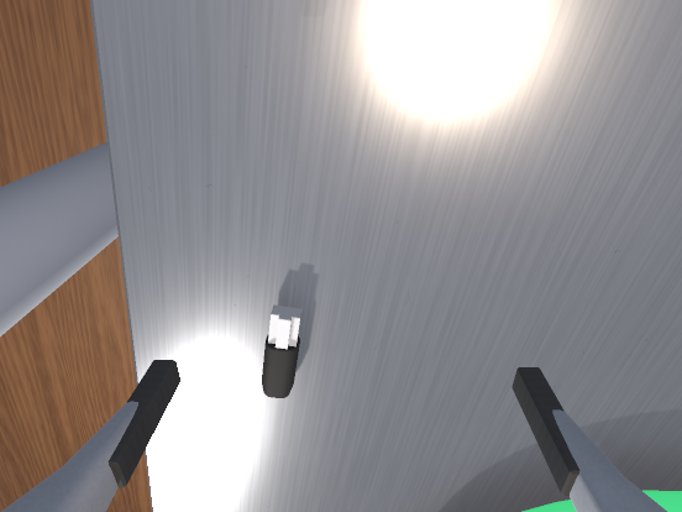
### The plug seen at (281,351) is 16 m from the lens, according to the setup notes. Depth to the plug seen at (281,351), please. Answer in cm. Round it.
It looks closer to 16 centimeters, so I'd double-check that 16 m.

